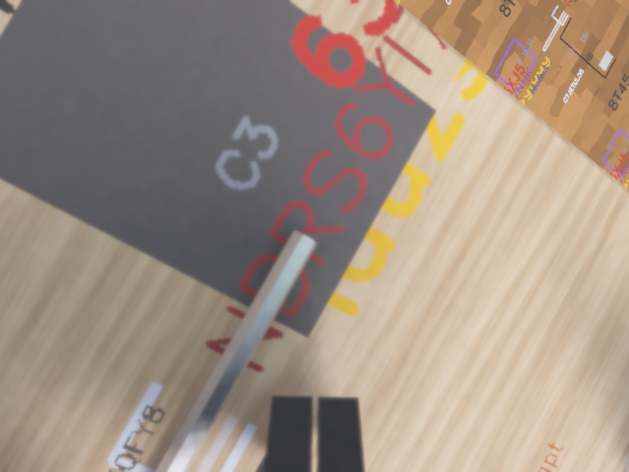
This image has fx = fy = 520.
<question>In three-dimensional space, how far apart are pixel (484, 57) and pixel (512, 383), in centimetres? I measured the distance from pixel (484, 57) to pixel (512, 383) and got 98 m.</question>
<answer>That 98 m doesn't fit this picture. I'd estimate 98cm.</answer>
